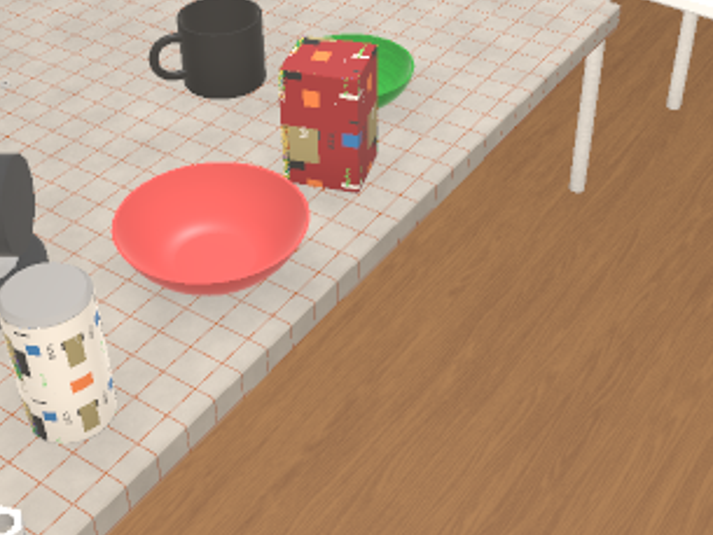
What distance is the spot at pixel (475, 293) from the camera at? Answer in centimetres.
193.5 centimeters

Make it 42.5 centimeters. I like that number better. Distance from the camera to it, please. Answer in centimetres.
193.5 centimeters

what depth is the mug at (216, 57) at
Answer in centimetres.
111.7 centimeters

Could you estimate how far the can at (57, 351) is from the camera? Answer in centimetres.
72.9 centimeters

